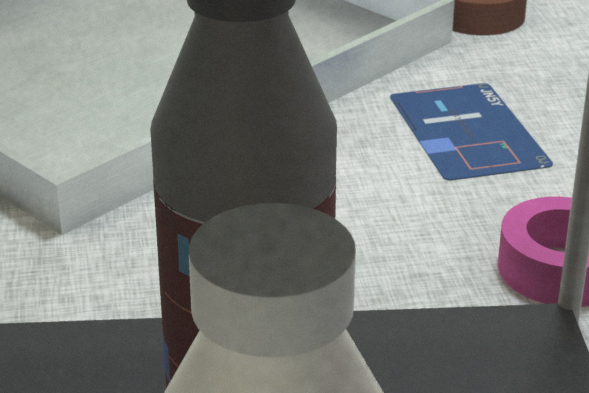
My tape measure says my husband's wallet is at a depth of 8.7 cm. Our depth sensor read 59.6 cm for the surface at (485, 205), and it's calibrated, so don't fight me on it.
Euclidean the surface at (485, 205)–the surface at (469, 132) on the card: 6.4 cm
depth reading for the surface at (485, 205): 59.6 cm
